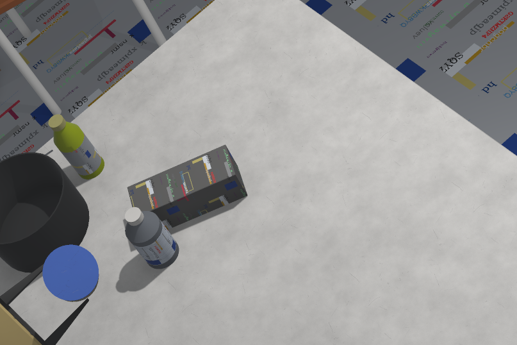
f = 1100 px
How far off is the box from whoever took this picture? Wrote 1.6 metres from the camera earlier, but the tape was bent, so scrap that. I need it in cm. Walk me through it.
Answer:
True size ≈ 18.9 cm
Edge pixels: (141, 210), (238, 169)
Size in the image = √((238 − 141)² + (210 − 169)²) = 105 px
Distance = focal length × true size ÷ size in the image = 1100 × 18.9 ÷ 105 = 198.0 cm
